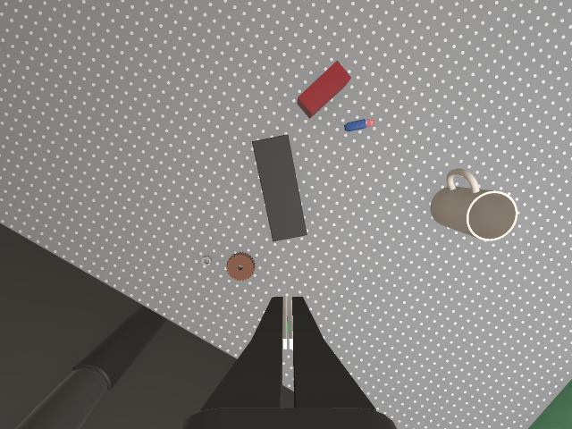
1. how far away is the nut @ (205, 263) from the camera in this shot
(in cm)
Along the camera's viewing axis, the nut @ (205, 263) is 53.7 centimeters out.
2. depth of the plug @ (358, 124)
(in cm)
The distance from the camera to the plug @ (358, 124) is 48.9 centimeters.
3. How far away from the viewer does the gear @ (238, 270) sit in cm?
The gear @ (238, 270) sits 52.9 centimeters from the camera.
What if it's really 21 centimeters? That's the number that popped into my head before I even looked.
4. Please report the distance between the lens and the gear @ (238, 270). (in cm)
The range from the camera to the gear @ (238, 270) is 52.9 centimeters.
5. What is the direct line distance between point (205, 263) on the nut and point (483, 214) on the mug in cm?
A straight line from point (205, 263) on the nut to point (483, 214) on the mug would be 48.6 centimeters long.
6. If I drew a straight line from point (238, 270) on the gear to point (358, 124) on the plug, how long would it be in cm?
The segment joining point (238, 270) on the gear and point (358, 124) on the plug has a length of 32.9 centimeters.
